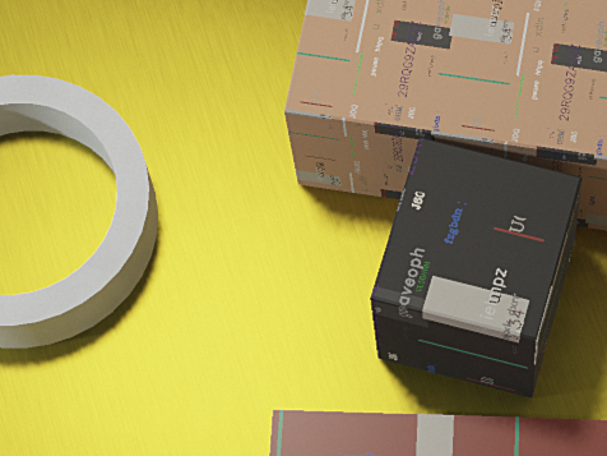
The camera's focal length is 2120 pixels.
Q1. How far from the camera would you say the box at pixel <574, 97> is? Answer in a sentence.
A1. It's roughly 0.73 meters from the lens.

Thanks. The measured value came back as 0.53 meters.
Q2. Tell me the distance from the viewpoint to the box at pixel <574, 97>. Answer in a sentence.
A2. The depth is 0.53 meters.

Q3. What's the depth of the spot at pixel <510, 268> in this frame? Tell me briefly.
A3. 0.51 meters from the camera.

